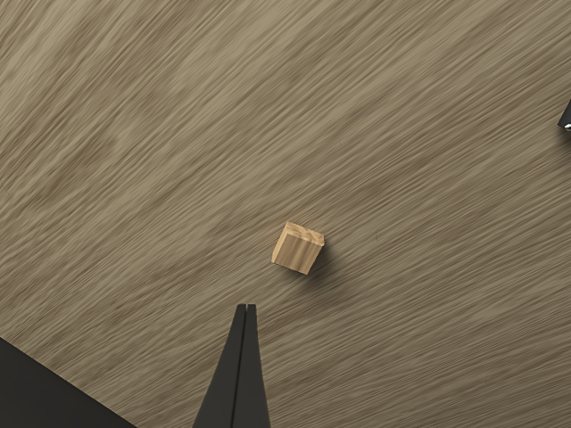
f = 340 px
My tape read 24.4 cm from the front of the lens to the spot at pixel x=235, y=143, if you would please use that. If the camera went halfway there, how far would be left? 12.2 cm
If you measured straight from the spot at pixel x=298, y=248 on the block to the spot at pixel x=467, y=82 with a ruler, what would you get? 16 cm
